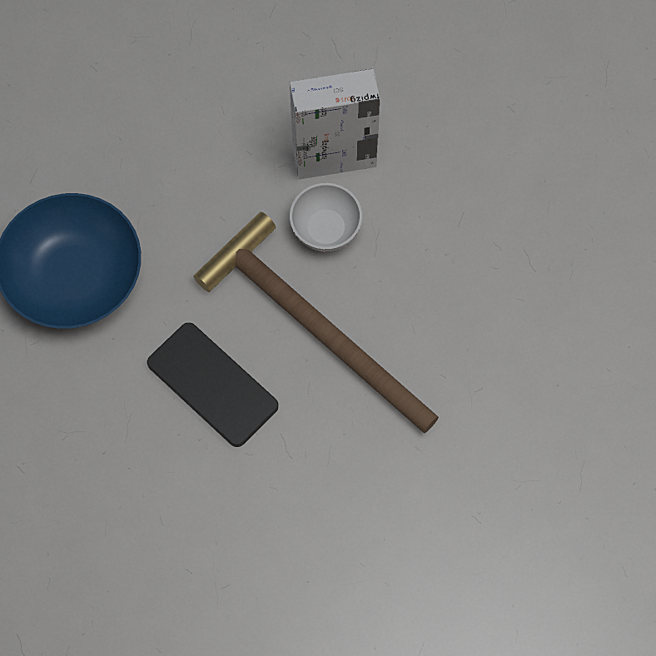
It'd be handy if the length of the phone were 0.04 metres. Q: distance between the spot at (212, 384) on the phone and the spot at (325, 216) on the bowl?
0.25 metres
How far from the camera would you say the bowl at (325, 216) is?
1.99 metres
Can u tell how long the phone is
0.15 metres
